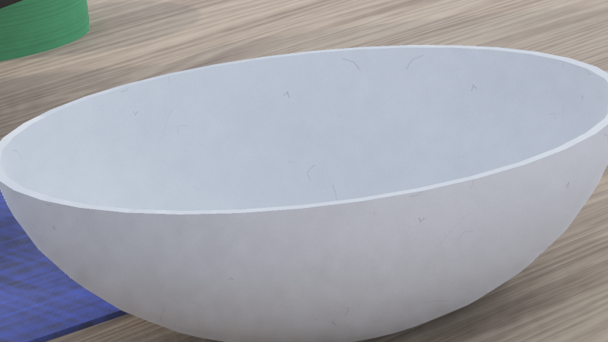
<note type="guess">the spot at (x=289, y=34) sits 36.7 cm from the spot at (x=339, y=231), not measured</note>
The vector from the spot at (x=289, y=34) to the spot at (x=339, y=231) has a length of 46.1 cm.
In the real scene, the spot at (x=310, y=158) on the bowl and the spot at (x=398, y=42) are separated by 26.8 cm, point to point.
